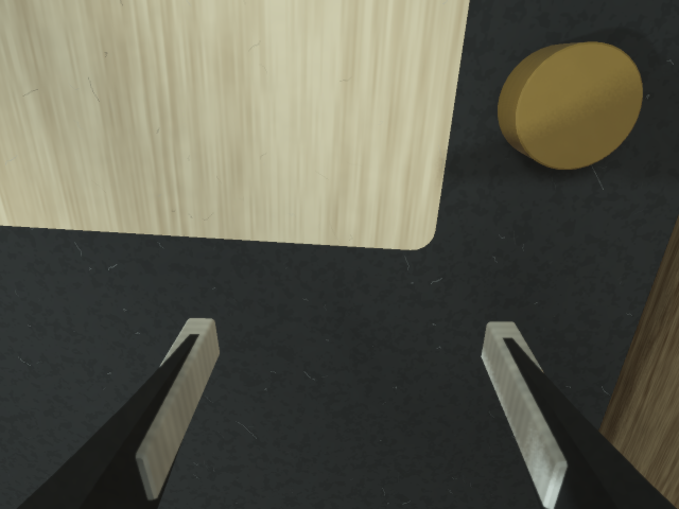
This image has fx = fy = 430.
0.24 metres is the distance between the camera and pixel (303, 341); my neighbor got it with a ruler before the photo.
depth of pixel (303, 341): 0.24 metres
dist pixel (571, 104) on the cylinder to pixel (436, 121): 0.052 metres
